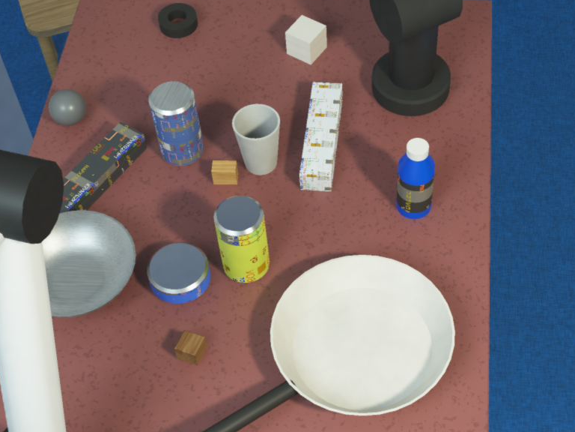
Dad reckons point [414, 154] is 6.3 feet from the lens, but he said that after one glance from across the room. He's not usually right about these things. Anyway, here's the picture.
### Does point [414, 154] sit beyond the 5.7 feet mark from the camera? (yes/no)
no

